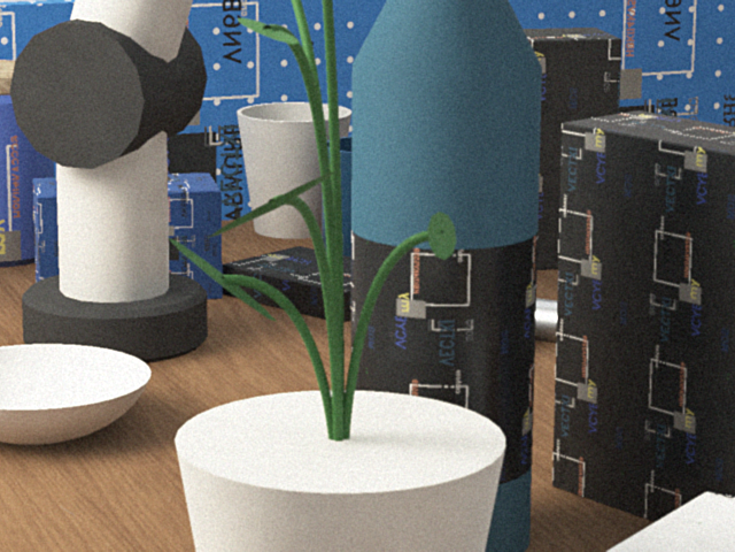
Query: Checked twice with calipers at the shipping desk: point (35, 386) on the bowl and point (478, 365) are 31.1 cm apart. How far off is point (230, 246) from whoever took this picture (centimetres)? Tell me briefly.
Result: It's 146.3 cm away.
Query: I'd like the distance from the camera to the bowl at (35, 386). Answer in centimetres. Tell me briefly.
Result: 112.2 cm.
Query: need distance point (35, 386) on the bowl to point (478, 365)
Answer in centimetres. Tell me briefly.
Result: I get 31.1 cm.
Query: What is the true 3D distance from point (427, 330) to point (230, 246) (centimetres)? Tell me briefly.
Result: Straight line: 58.8 cm.
